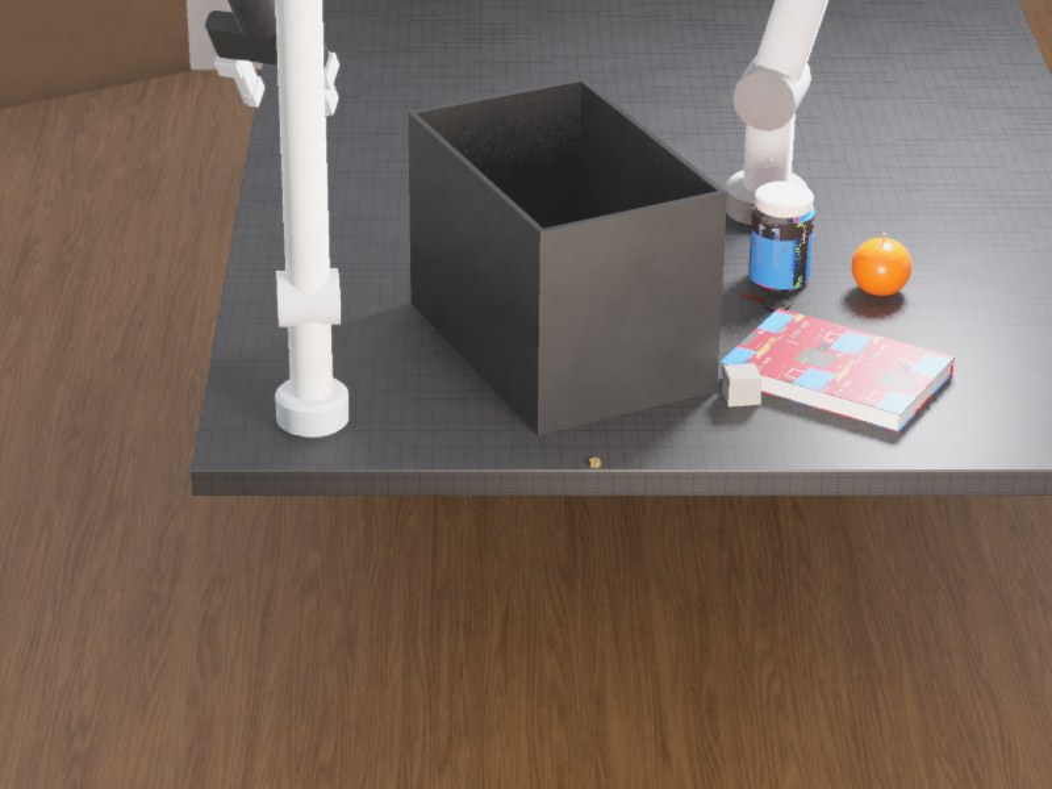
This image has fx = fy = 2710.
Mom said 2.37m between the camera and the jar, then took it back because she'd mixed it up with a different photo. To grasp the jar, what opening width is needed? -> 0.06m.
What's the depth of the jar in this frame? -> 2.85m.
